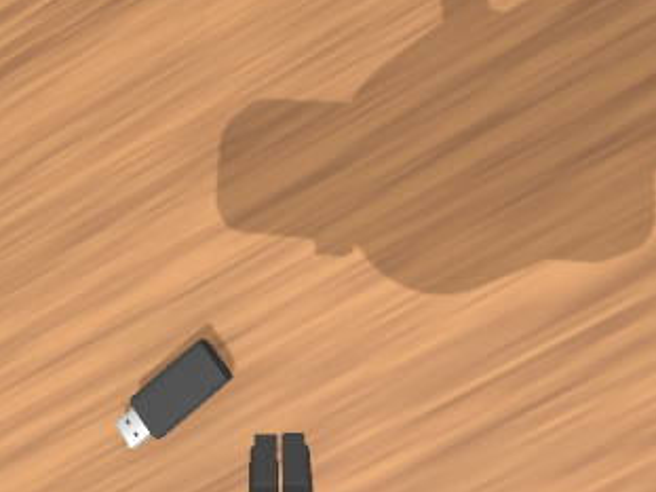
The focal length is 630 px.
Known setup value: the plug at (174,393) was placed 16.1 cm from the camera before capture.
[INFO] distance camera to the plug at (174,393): 16.1 cm
